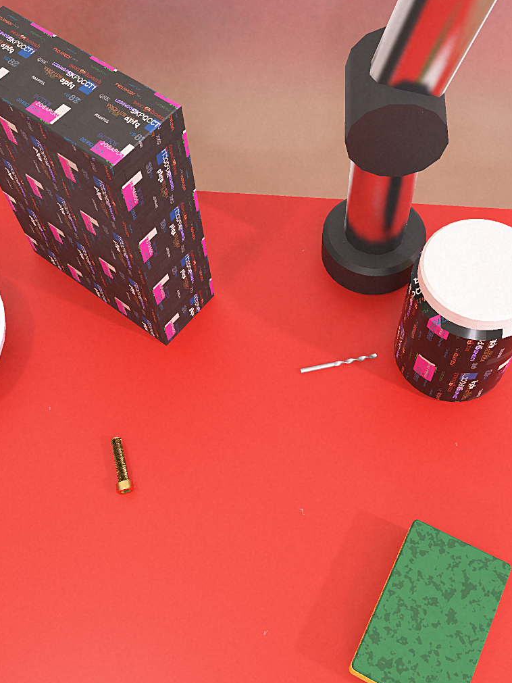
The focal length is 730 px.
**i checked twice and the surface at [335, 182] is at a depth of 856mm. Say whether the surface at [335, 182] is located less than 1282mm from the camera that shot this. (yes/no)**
yes

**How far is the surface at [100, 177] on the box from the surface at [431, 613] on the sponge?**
roughly 354mm

